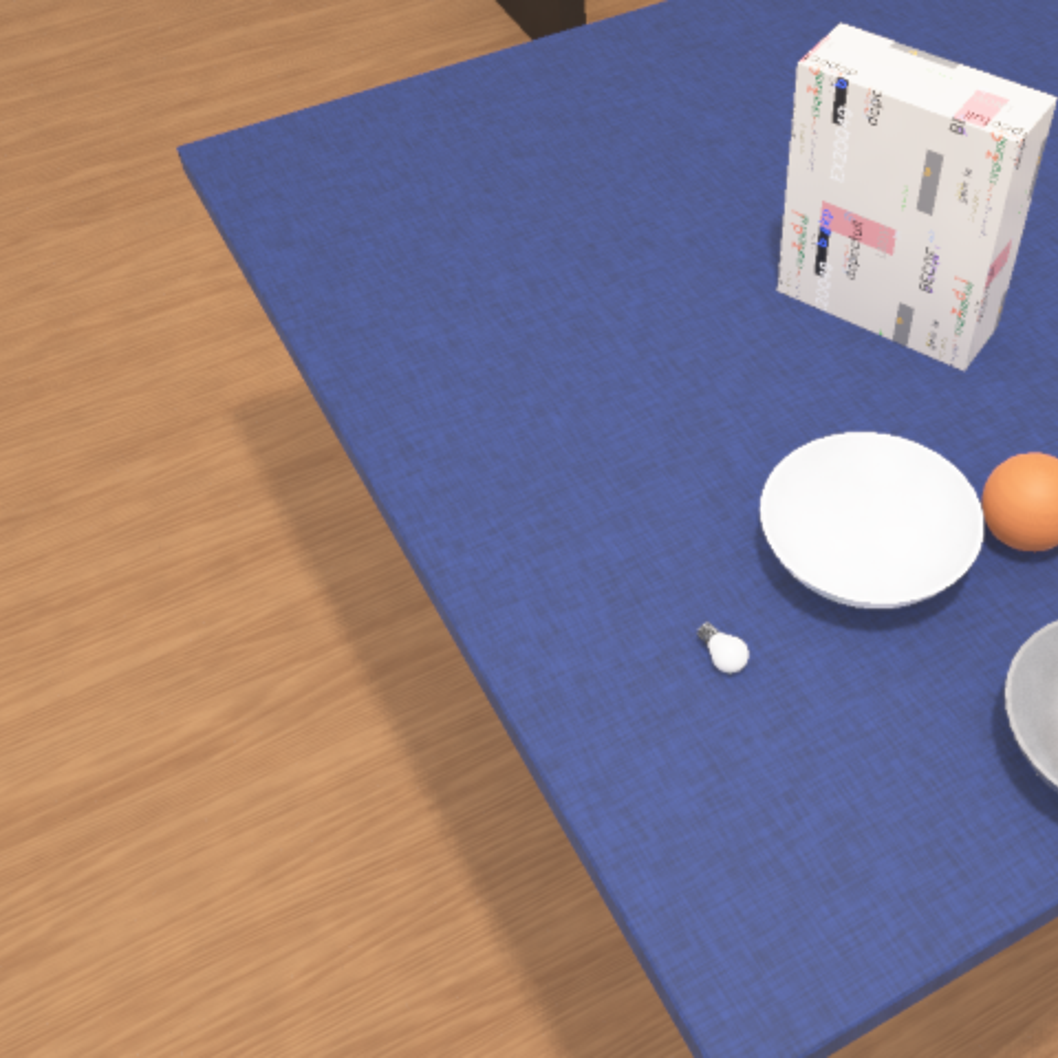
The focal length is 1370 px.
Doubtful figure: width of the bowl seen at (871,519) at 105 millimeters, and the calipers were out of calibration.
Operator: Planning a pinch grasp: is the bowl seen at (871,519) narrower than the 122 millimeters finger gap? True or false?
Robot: false
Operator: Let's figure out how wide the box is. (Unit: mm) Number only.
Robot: 176
